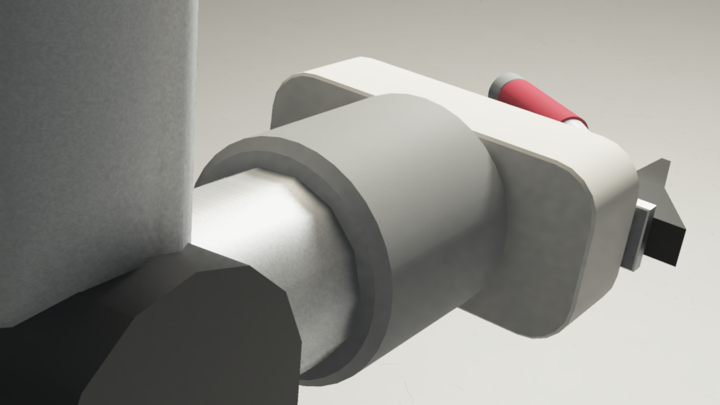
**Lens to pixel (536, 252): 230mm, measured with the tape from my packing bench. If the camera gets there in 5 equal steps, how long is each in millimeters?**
46

